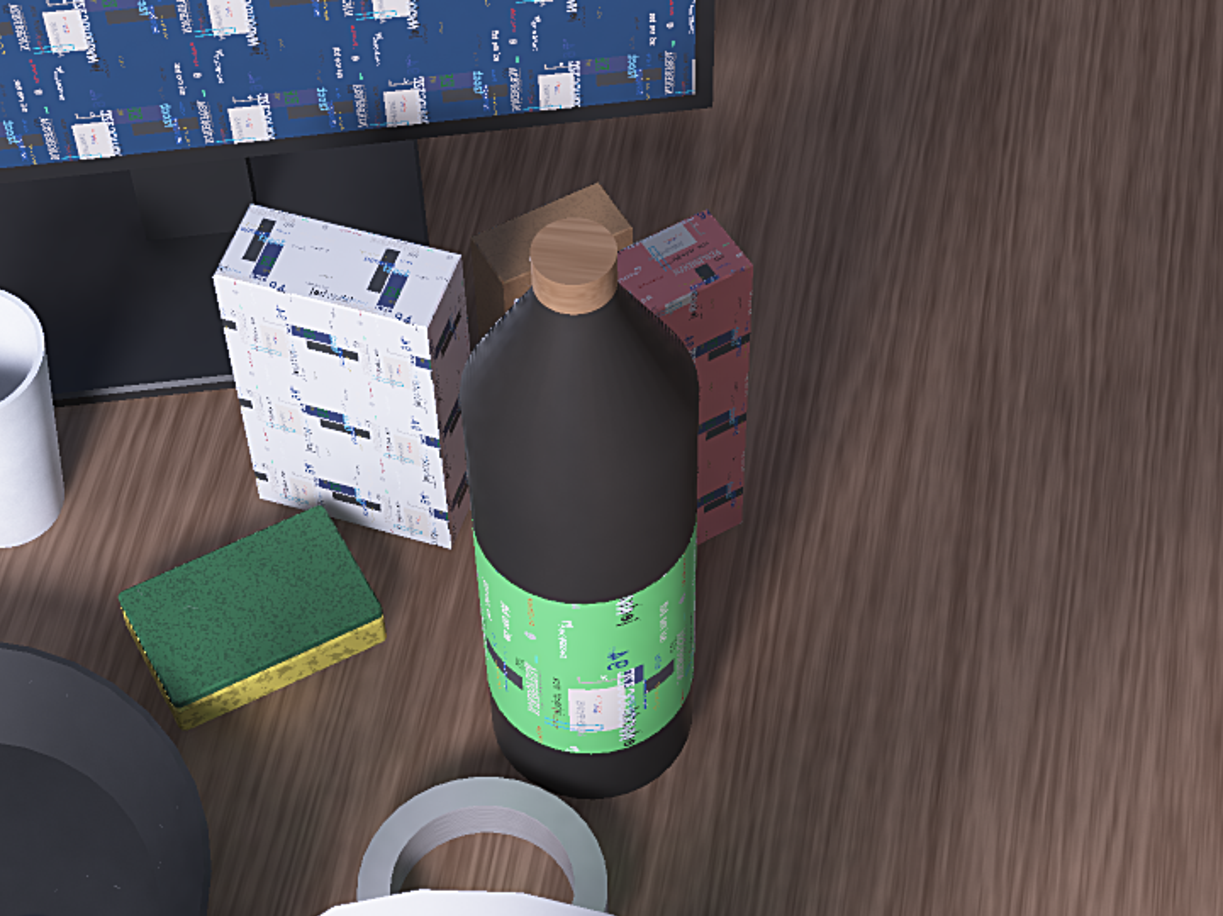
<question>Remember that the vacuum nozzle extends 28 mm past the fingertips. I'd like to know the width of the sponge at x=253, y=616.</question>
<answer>Around 69 mm</answer>
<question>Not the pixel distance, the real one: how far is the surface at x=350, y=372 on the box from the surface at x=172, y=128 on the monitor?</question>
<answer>Around 185 mm</answer>
